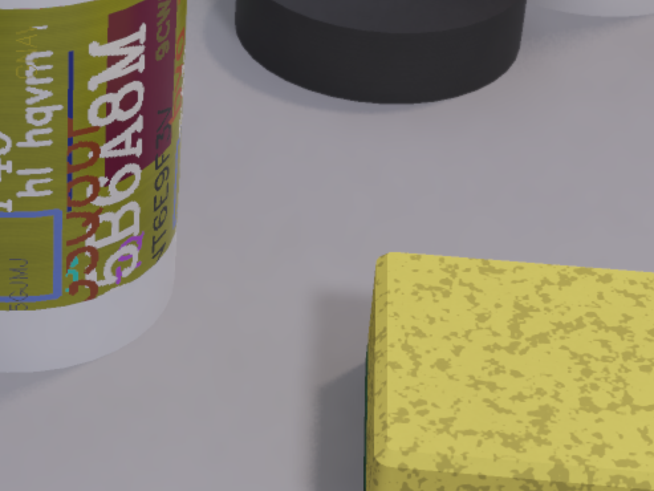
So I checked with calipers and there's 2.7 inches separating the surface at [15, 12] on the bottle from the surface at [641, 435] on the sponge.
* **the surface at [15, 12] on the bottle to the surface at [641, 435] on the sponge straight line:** 2.7 inches
